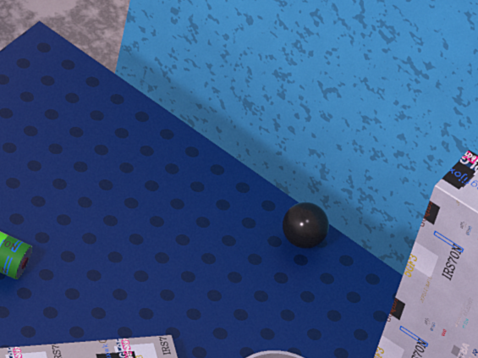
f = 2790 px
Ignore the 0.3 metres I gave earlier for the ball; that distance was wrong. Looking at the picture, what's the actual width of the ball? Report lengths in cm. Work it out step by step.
Distance from the camera: about 254.0 cm
Edge pixels: (282, 225), (328, 225)
Size in the image = 328 - 282 = 46 px
True size = distance from the camera * size in the image / focal length = 254.0 * 46 / 2790 = 4.2 cm
